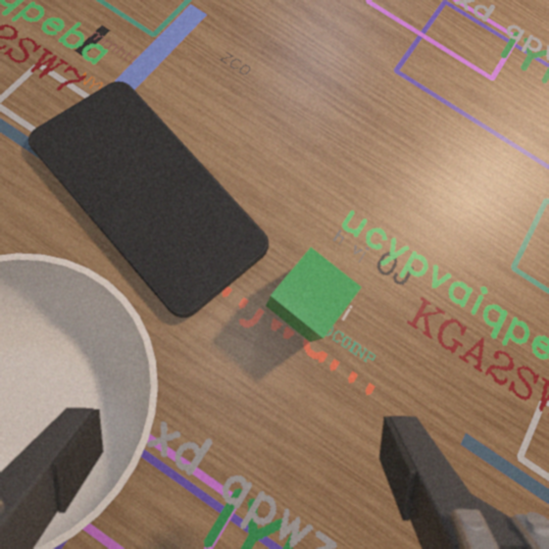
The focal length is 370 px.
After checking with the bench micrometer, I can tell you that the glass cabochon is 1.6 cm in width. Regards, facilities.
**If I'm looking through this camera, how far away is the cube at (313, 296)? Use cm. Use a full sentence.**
The range from the camera to the cube at (313, 296) is 18.8 cm.

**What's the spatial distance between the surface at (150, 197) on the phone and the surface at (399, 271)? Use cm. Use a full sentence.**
The Euclidean distance from the surface at (150, 197) on the phone to the surface at (399, 271) measures 15.9 cm.

